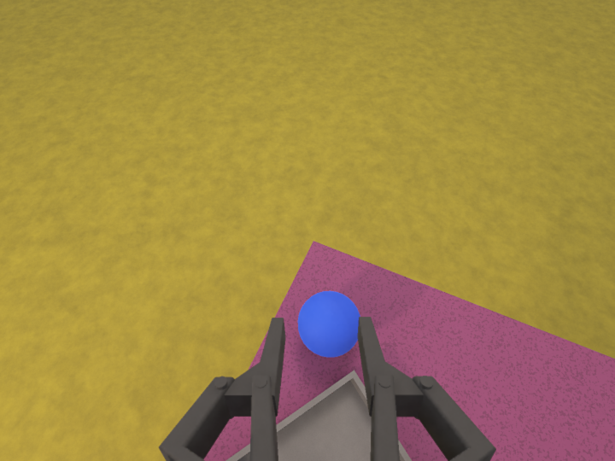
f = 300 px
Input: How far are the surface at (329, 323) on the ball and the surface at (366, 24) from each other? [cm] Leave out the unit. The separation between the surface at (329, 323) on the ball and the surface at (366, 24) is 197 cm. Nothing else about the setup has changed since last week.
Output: 197
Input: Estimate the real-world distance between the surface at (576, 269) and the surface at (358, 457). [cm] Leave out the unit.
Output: 104.8
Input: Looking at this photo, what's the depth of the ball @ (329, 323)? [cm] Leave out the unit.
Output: 23.9
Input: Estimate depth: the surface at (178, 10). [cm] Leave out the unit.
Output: 179.9
